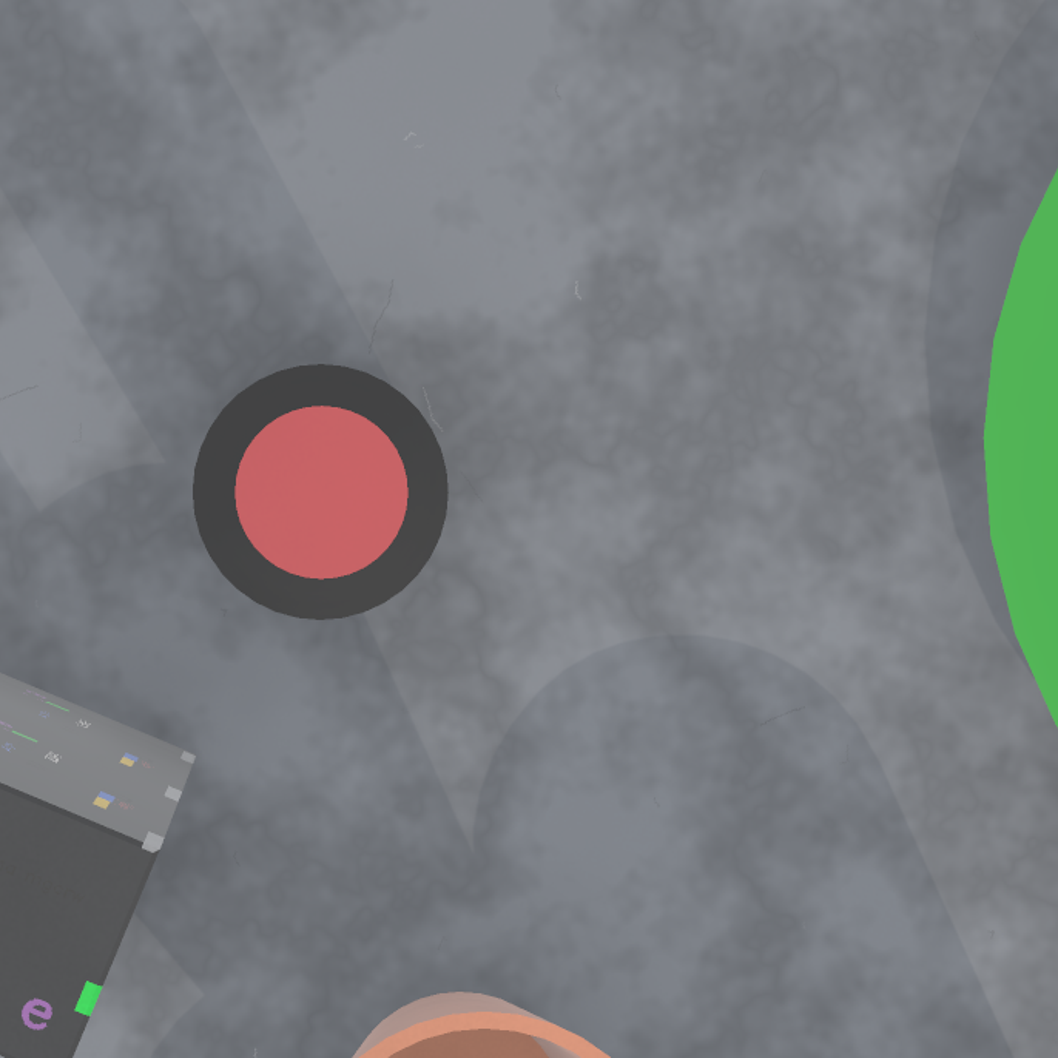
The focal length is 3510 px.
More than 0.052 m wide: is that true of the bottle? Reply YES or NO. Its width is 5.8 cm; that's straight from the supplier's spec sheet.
YES.
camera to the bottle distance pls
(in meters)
That's 0.767 m.
